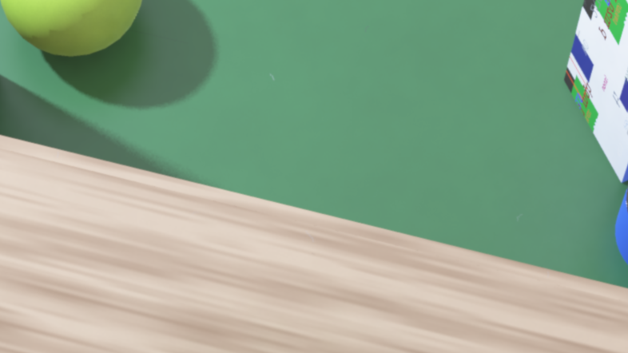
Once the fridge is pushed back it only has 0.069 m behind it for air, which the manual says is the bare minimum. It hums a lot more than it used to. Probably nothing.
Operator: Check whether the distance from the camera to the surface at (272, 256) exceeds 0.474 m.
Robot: Yes.
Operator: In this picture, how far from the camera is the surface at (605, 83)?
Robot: 1.142 m.
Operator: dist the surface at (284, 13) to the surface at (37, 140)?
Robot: 0.153 m.
